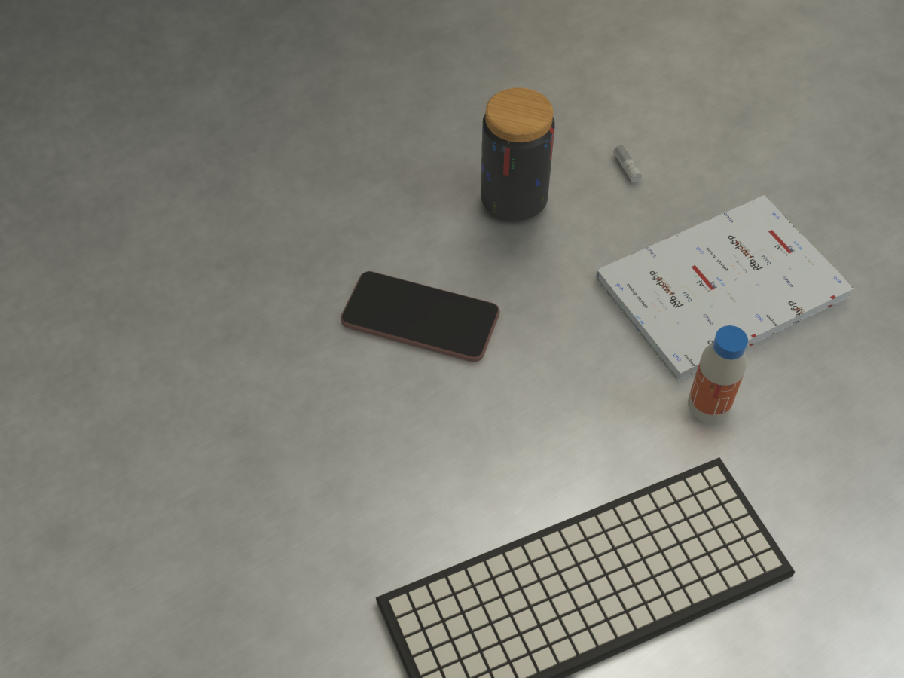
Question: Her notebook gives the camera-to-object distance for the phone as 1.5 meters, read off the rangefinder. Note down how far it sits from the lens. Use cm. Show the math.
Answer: Distance ≈ 150.0 cm (your figure)
No estimate is needed, so the answer is 150.0 cm.
